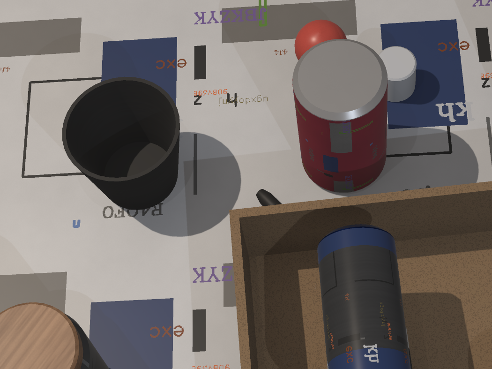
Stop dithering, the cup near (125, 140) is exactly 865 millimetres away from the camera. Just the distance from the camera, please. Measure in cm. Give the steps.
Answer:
Depth = 86.5 cm, as given
So the depth is 86.5 cm.
